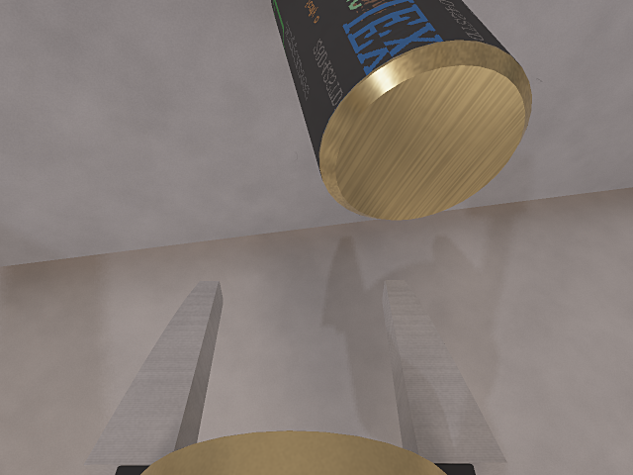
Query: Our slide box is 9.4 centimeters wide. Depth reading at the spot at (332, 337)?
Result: 31.7 centimeters
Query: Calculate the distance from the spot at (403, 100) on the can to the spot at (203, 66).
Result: 14.5 centimeters
